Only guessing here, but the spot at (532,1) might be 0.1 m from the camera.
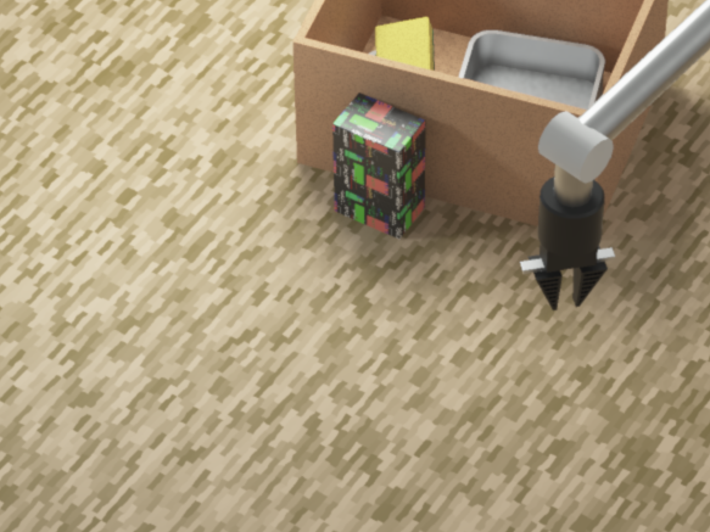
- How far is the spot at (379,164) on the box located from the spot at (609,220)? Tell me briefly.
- ~0.3 m
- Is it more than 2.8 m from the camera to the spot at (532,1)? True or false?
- True
